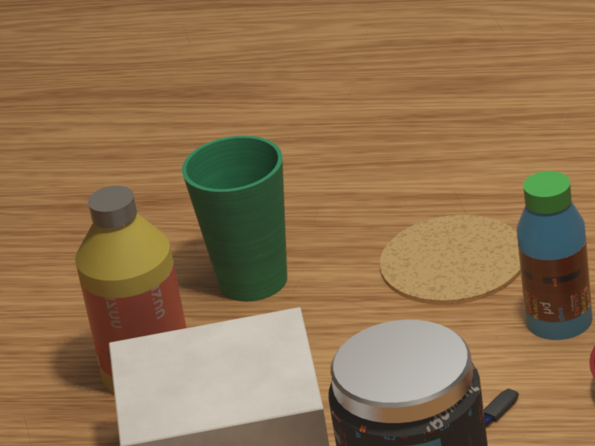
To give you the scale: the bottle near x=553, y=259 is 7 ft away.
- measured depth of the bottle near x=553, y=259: 7 ft
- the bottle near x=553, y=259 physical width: 0.2 ft
